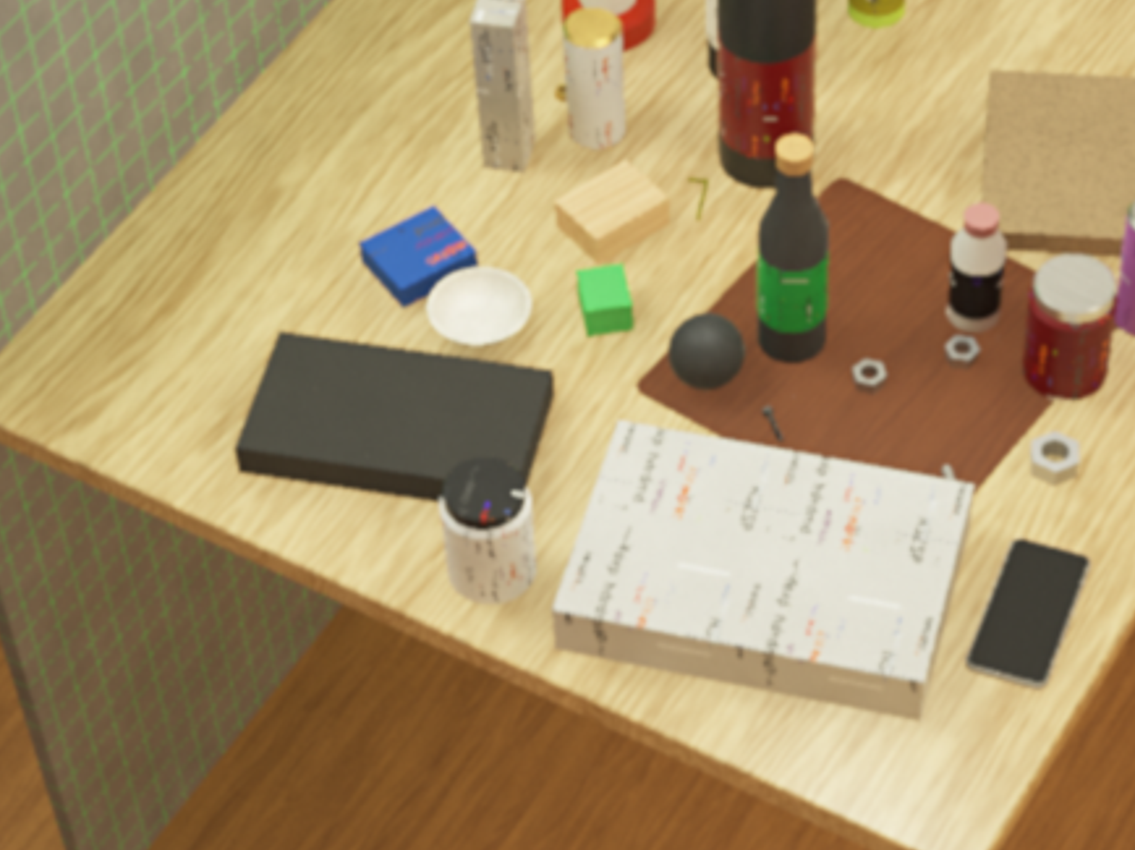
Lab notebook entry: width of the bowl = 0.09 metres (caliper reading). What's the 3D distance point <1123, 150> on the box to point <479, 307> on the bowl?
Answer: Straight line: 0.62 metres.
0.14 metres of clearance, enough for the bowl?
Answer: yes
